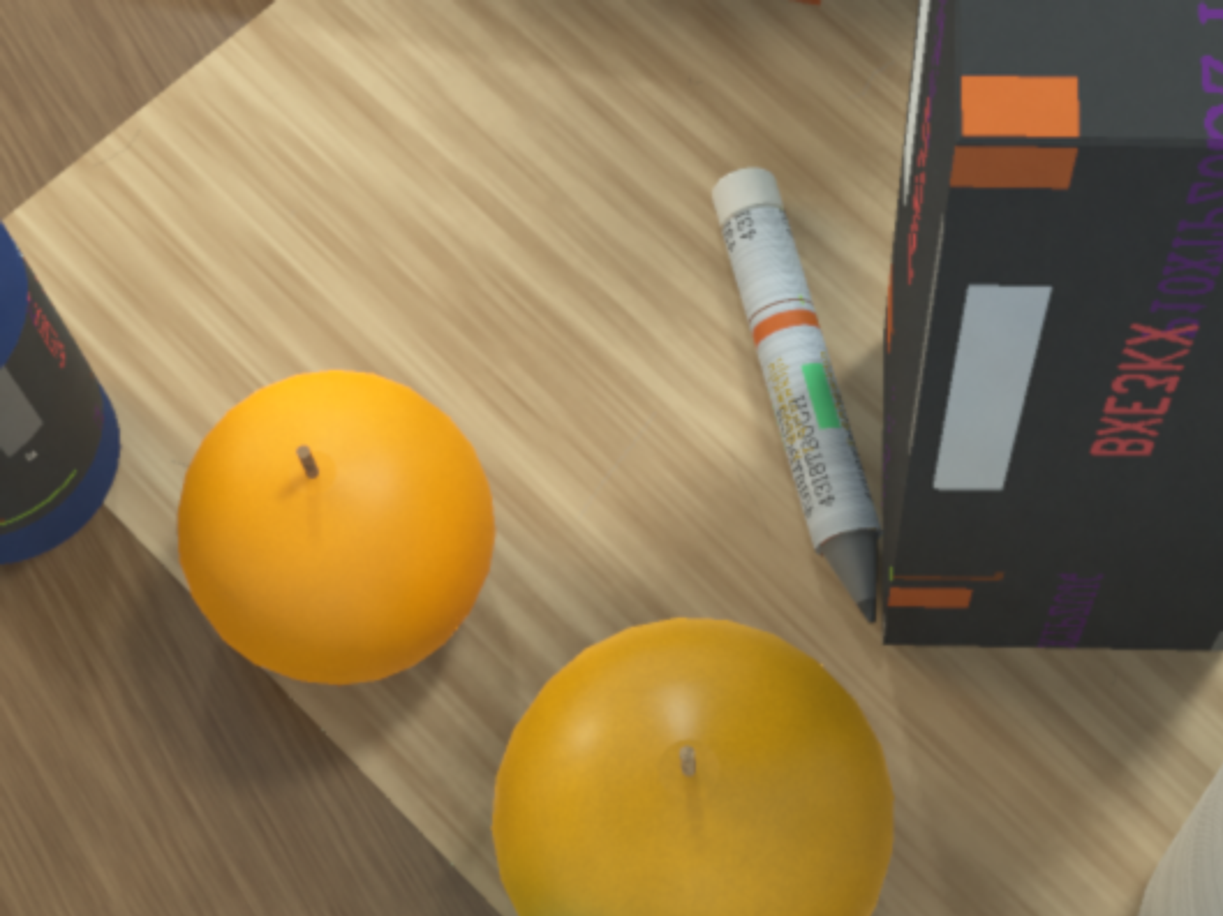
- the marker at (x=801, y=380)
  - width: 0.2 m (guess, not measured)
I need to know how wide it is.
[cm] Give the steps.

Depth: about 50.9 cm
Endpoints: (773, 406), (837, 387)
Size in pixels = sqrt((837 - 773)^2 + (406 - 387)^2) = 67 px
Focal length: about 2460 px
Real size = depth * size in pixels / focal length = 50.9 * 67 / 2460 = 1.4 cm
